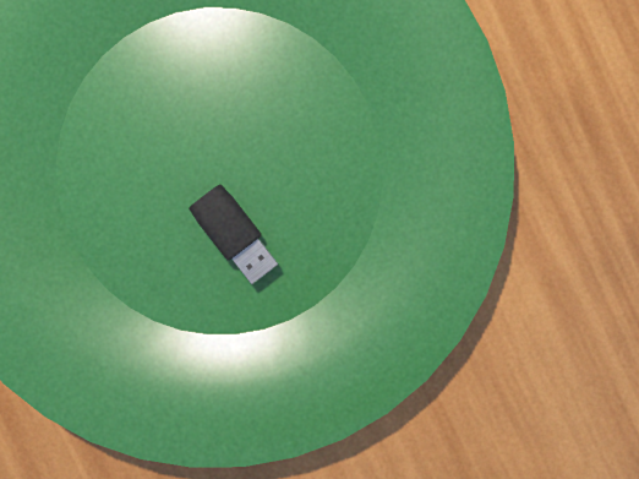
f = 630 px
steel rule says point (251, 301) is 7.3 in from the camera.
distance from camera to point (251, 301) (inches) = 7.3
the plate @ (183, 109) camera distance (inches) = 7.3
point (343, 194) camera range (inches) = 7.3
